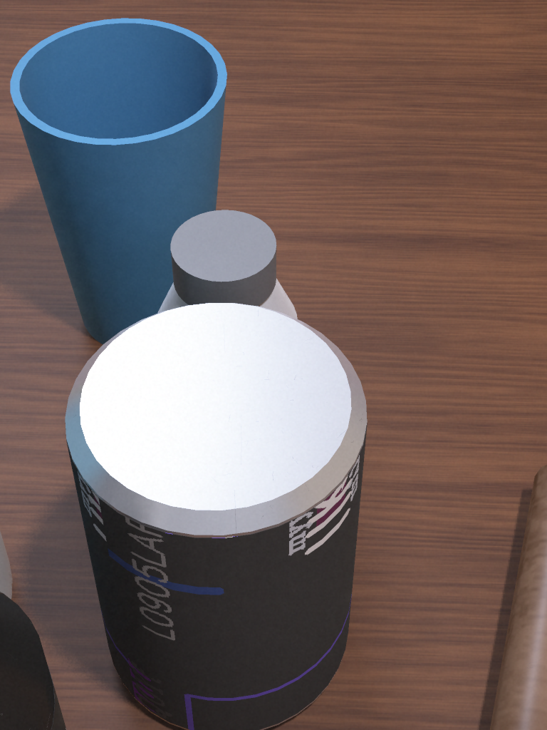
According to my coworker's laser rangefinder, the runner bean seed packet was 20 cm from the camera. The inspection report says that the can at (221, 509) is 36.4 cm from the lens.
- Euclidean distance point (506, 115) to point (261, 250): 33.6 cm.
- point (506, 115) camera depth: 73.8 cm.
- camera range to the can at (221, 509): 36.4 cm.
